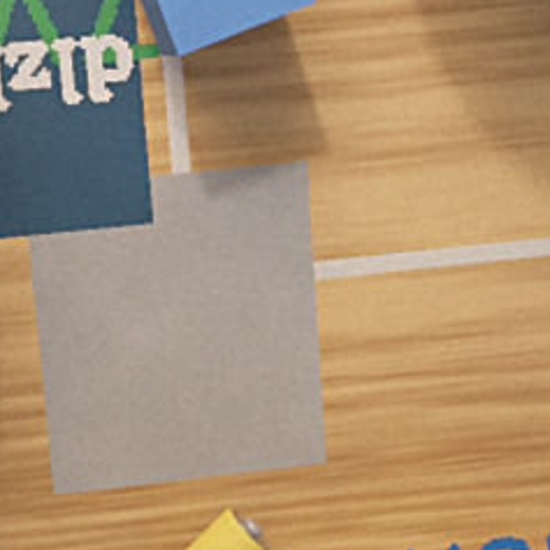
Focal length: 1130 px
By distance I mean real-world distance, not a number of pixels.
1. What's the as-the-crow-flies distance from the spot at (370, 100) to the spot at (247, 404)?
Straight line: 55 millimeters.
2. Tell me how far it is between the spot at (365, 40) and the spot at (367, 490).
It's about 78 millimeters.
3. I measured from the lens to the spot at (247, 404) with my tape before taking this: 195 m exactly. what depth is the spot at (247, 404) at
That 195 m doesn't fit this picture. I'd estimate 195 millimeters.
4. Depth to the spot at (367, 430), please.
Maybe 201 millimeters.
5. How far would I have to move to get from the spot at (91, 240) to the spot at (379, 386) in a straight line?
I'd say 56 millimeters.
